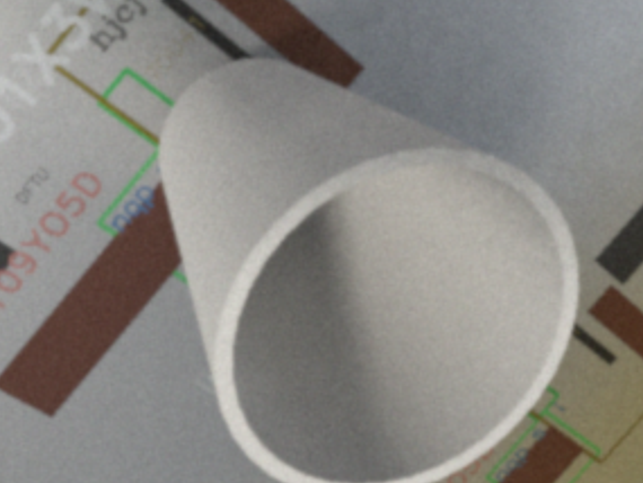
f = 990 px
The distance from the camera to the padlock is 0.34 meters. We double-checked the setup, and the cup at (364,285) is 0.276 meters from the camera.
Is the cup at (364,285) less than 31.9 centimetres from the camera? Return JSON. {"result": true}
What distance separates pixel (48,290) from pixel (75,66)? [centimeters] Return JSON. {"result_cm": 7}
